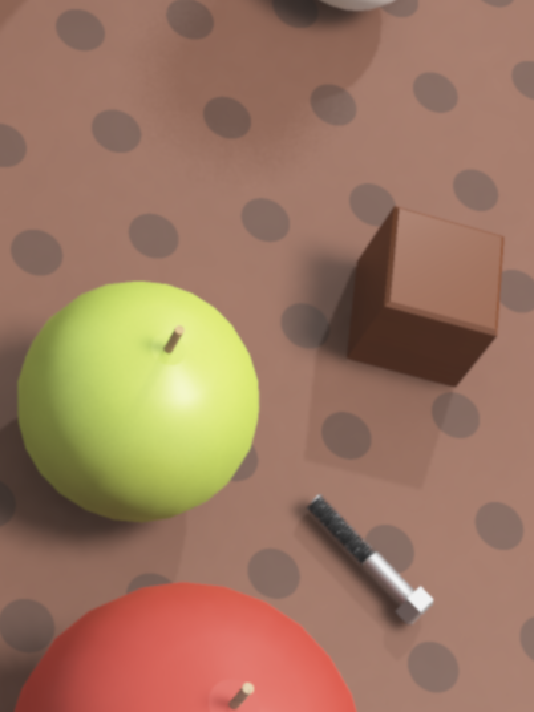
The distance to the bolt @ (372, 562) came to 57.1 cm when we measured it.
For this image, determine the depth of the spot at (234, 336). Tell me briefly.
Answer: 54.5 cm.
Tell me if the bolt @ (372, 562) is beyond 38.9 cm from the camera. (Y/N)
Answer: Y
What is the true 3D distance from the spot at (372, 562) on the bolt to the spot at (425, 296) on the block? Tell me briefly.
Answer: Straight line: 6.6 cm.
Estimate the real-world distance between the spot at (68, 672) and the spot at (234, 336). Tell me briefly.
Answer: 9.8 cm
